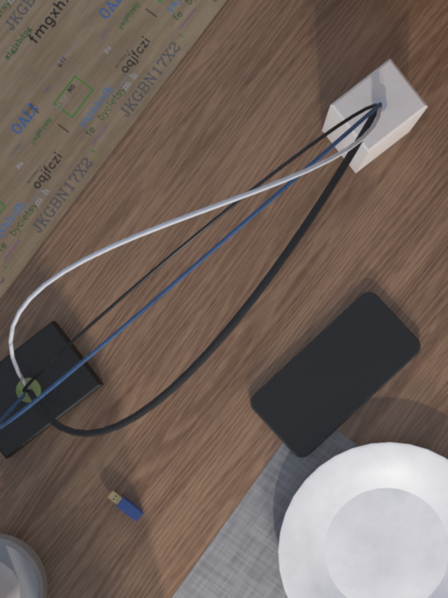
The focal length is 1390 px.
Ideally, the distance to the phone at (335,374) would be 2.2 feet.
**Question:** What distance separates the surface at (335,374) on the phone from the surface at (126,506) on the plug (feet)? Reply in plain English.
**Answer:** It's about 0.8 feet.

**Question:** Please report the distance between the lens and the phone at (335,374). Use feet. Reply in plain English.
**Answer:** It's 4.3 feet away.

